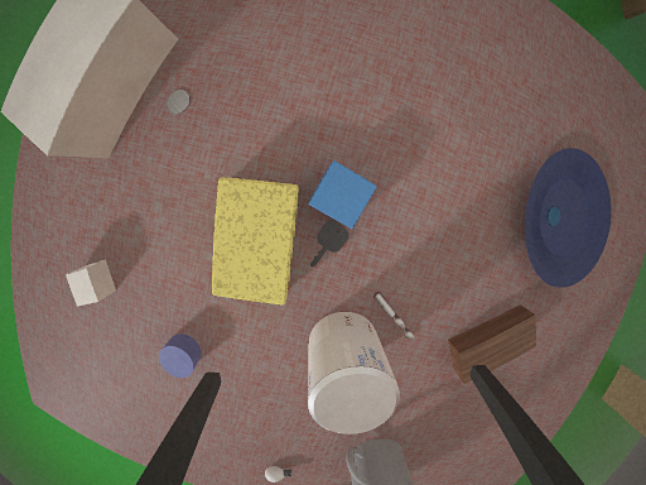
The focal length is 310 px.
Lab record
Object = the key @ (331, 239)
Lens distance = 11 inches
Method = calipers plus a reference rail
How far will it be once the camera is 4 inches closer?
7 inches

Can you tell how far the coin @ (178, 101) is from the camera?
10 inches

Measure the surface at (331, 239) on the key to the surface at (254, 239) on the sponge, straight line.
3 inches

